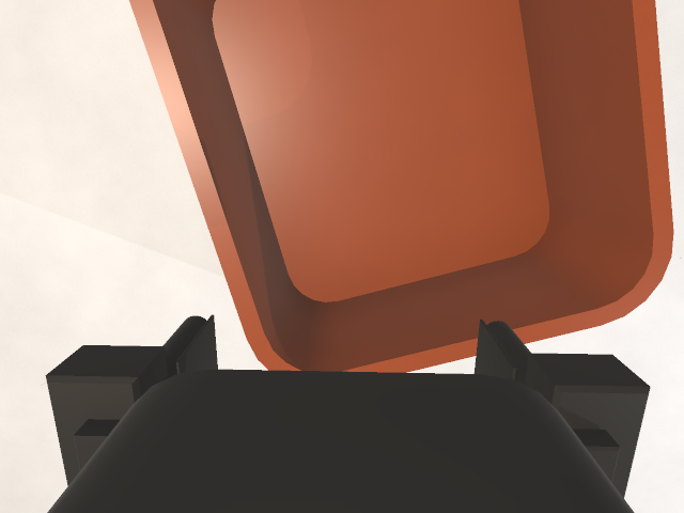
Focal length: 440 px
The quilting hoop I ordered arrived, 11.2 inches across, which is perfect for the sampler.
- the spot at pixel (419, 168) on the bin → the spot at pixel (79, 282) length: 8.4 inches
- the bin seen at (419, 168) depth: 9.7 inches
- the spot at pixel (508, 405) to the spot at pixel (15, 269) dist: 11.6 inches
